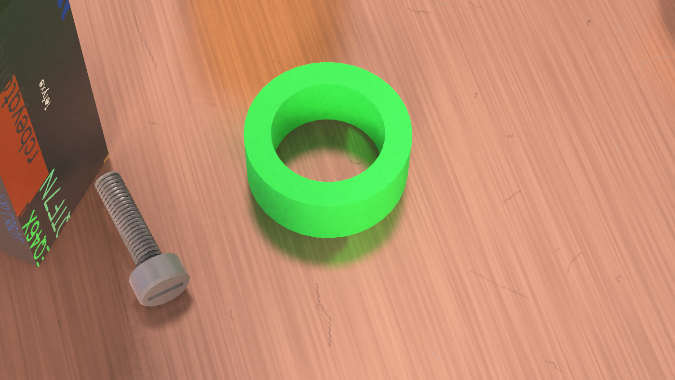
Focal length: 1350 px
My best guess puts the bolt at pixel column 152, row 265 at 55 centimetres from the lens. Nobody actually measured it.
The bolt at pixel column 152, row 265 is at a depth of 36 centimetres.
